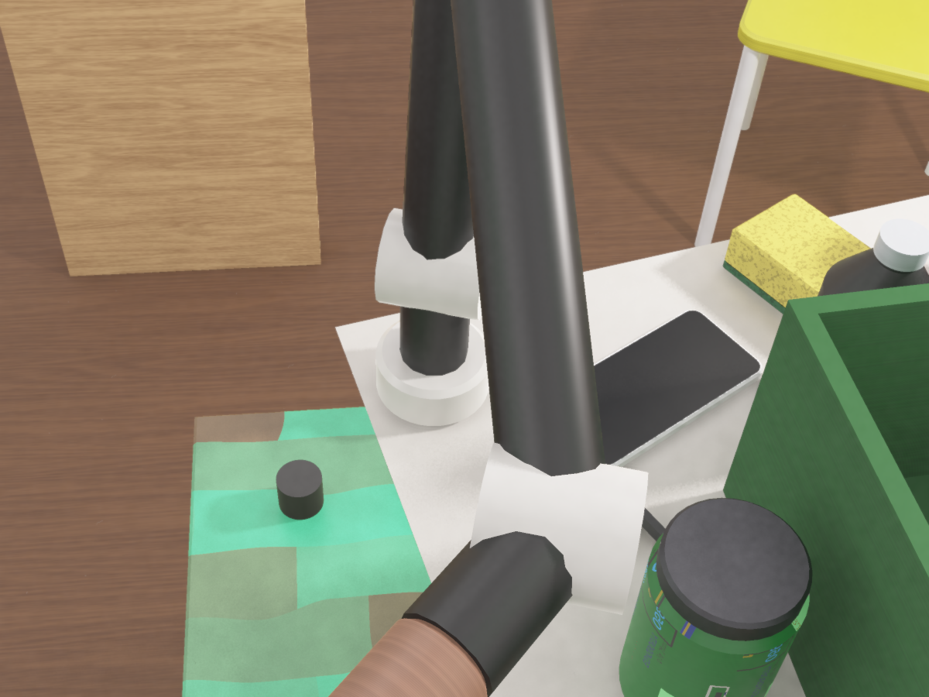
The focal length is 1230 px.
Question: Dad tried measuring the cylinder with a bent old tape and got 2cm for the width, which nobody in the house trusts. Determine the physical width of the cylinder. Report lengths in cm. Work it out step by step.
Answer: Distance from the camera ≈ 71.9 cm
Endpoints: (277, 491), (322, 488)
Apparent size = √((322 - 277)² + (491 - 488)²) = 45 px
True size = distance from the camera · apparent size / focal length = 71.9 · 45 / 1230 = 2.6 cm
